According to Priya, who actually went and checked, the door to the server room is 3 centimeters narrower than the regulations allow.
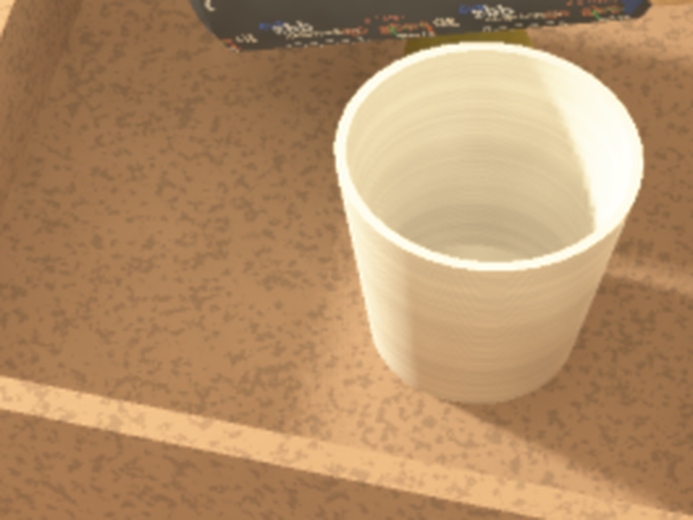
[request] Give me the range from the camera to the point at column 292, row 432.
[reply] about 116.3 centimeters
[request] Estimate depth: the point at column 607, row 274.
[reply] about 120.7 centimeters
